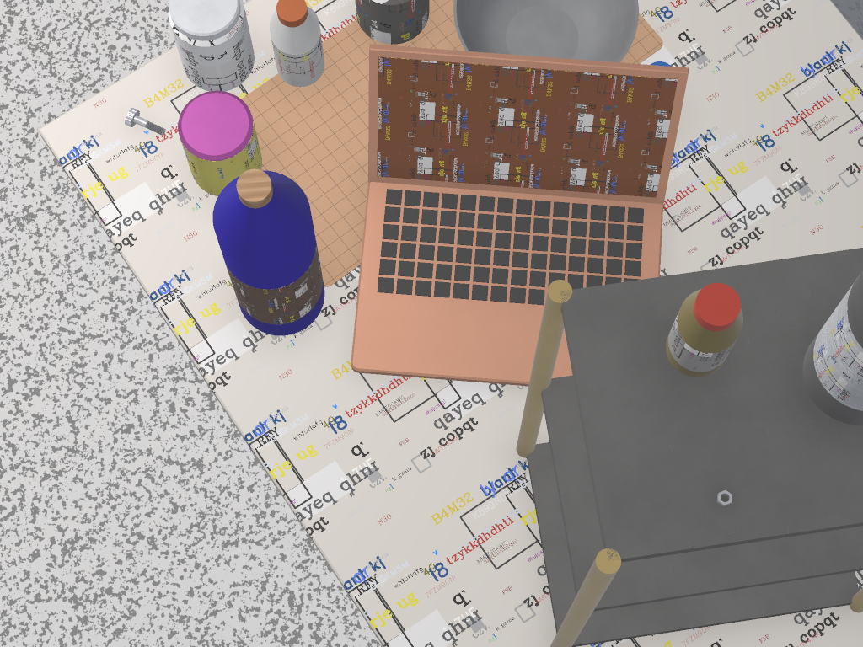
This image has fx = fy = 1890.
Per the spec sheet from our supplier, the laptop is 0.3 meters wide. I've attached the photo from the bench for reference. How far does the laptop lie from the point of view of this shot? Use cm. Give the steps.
True size = 30.0 cm, as given
Edge pixels: (365, 208), (661, 230)
Size in the image = sqrt((661 - 365)**2 + (230 - 208)**2) = 297 px
Depth = focal length * true size / size in the image = 1890 * 30.0 / 297 = 190.9 cm
